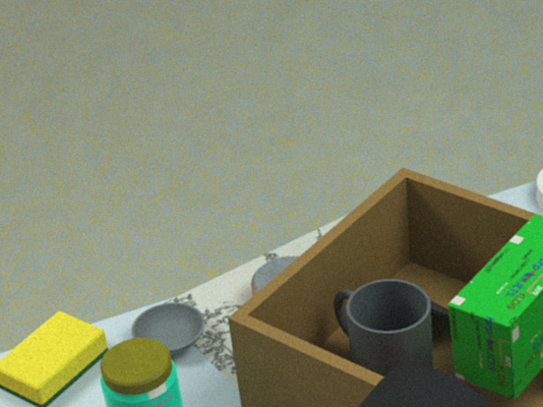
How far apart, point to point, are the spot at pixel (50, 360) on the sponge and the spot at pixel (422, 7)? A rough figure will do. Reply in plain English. It comes to 2.2 m.
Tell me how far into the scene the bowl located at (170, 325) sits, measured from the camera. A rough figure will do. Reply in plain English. The bowl located at (170, 325) sits about 1.5 m away.
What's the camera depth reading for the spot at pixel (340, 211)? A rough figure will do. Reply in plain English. 2.7 m, roughly.
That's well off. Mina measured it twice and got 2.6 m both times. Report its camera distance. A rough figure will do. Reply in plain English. 2.6 m.
